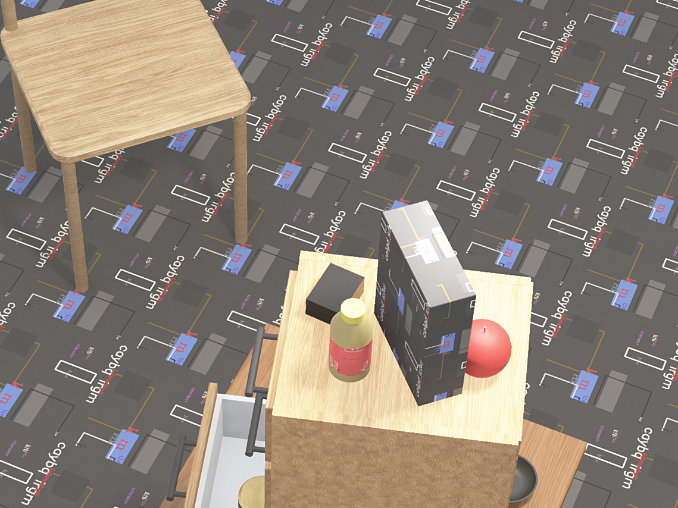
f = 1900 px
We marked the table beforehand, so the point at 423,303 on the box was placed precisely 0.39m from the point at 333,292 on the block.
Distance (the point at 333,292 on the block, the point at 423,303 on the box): 0.39m
